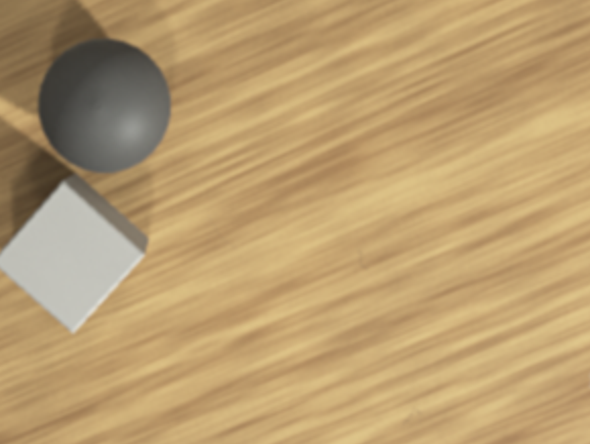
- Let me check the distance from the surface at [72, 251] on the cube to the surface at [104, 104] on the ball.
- roughly 4.4cm
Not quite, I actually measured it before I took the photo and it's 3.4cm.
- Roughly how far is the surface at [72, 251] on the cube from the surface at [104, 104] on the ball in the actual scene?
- 3.4cm
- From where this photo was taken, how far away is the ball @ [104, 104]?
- roughly 17.4cm
